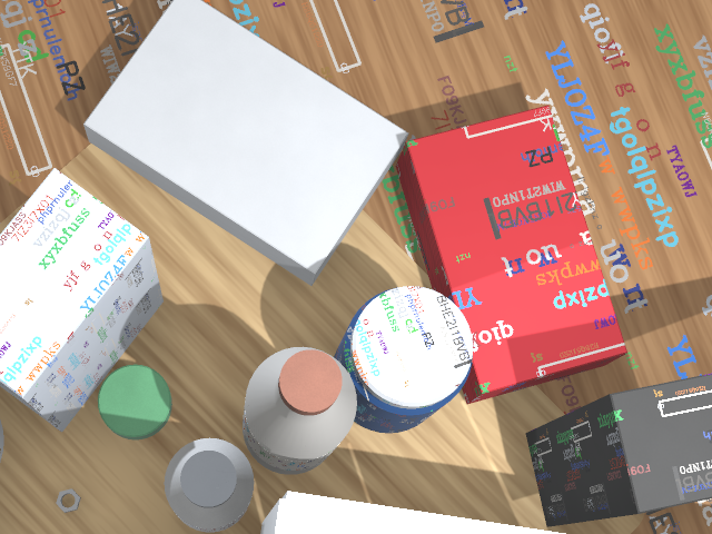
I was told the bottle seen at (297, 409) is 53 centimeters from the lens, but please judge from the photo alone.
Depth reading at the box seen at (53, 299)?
76.4 centimeters
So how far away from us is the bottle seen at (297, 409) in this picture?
72.5 centimeters
